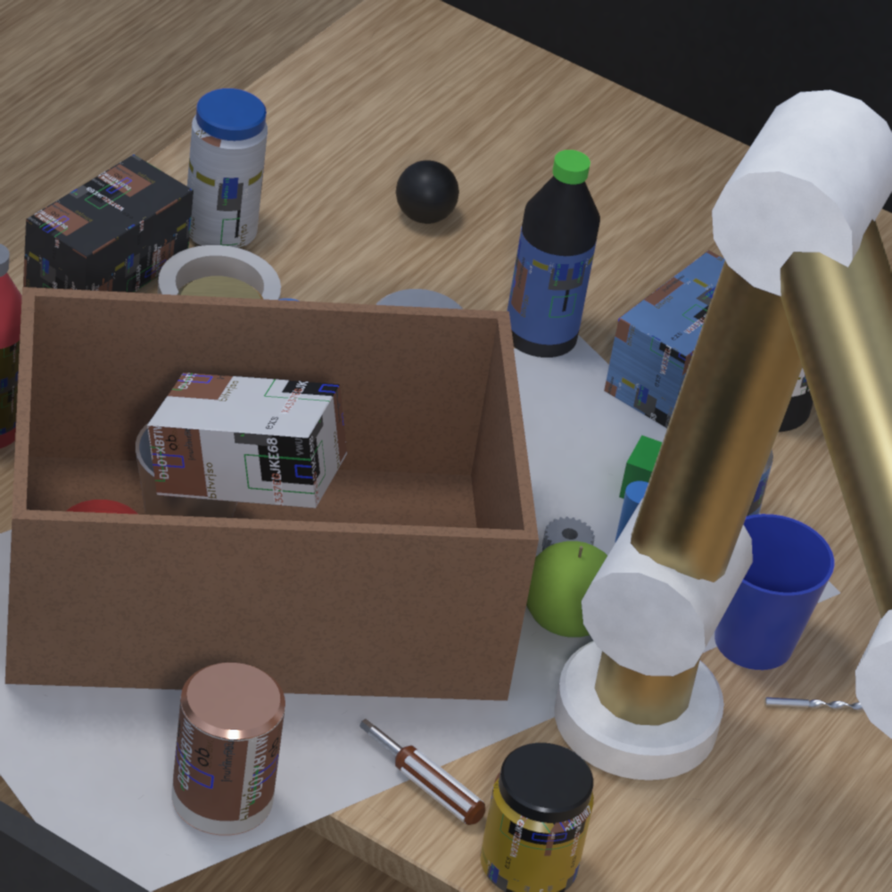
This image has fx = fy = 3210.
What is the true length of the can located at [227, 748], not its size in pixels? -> 13cm
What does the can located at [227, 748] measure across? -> 7cm
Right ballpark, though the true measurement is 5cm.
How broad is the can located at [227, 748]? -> 5cm
